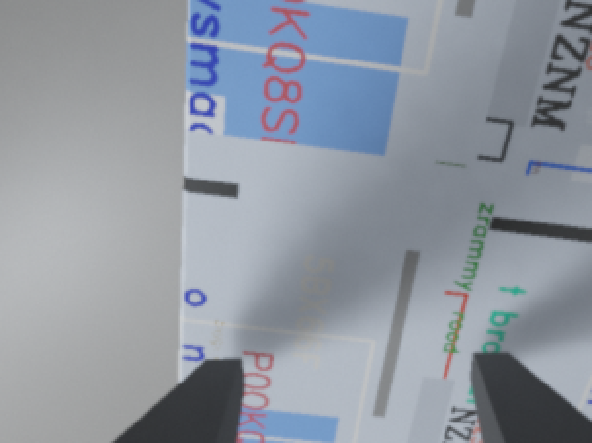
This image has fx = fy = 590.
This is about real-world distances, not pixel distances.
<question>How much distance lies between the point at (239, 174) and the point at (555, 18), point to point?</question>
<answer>5.7 centimeters</answer>
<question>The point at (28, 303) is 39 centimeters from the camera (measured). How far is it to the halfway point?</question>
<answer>19.5 centimeters</answer>
